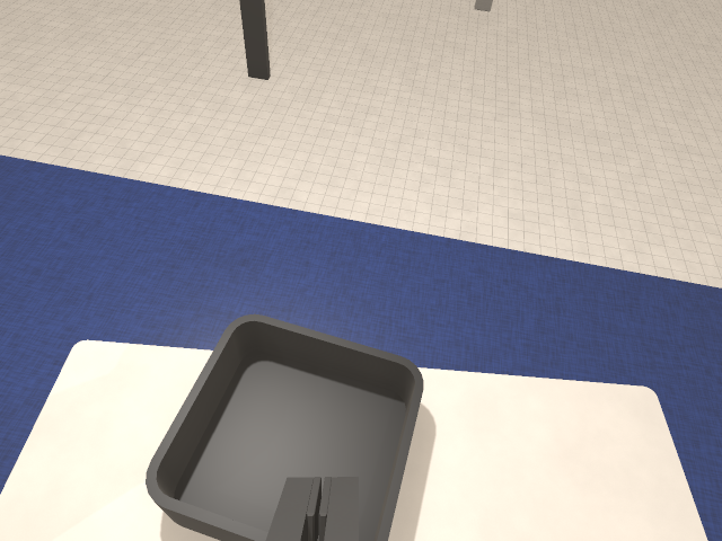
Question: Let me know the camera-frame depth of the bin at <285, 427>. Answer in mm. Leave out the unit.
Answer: 445

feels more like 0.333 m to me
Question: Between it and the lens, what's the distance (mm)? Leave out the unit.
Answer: 445

